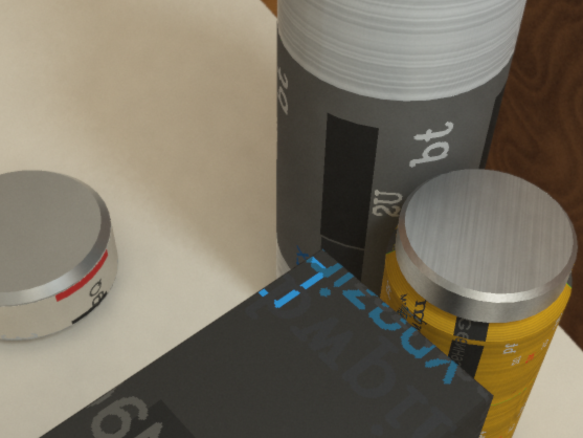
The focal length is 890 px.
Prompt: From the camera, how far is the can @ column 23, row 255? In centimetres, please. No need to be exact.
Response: 41

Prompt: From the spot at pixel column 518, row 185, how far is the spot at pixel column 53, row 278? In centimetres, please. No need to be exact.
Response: 21

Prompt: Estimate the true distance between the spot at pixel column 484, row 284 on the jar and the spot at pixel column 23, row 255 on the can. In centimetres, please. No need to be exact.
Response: 22

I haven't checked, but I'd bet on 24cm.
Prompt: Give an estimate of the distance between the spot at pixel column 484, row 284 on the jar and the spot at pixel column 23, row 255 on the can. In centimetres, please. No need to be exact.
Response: 22

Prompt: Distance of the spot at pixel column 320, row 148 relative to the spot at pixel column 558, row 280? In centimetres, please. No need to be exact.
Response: 10

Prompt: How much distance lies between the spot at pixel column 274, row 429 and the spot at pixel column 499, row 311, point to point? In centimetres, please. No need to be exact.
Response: 11

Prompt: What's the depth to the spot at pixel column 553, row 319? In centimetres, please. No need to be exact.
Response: 30

